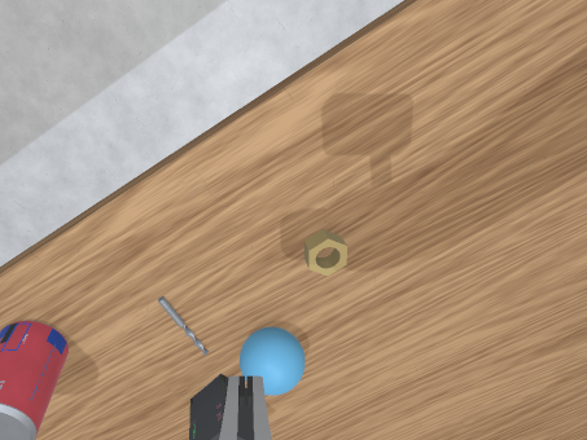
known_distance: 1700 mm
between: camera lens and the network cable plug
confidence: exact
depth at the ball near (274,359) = 399 mm
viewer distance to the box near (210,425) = 429 mm
